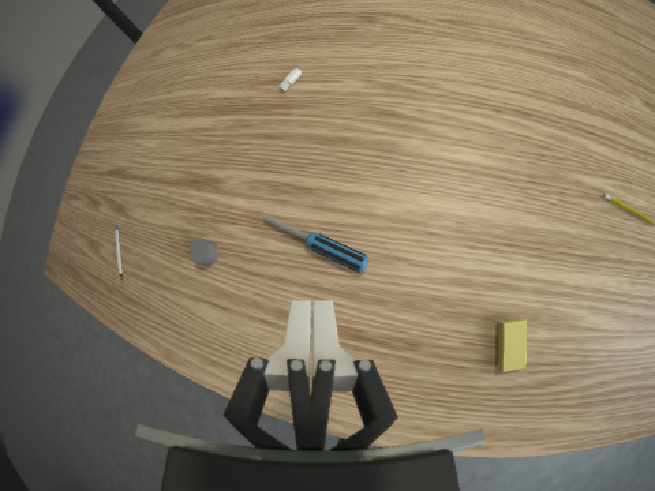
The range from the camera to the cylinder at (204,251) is 35.7 cm.
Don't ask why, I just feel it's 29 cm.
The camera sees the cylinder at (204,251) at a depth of 35.7 cm.
